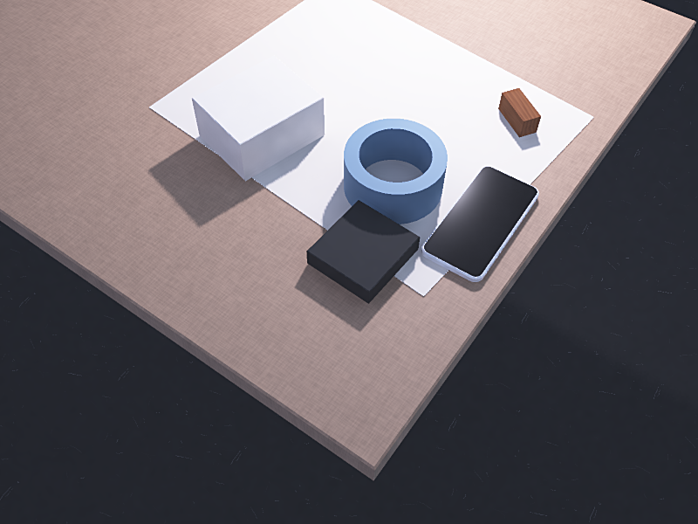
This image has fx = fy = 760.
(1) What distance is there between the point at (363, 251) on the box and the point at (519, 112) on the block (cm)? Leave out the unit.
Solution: 26.2
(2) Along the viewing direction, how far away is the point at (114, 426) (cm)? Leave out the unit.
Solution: 162
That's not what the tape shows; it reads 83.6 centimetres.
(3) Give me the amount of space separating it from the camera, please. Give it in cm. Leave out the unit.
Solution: 83.6
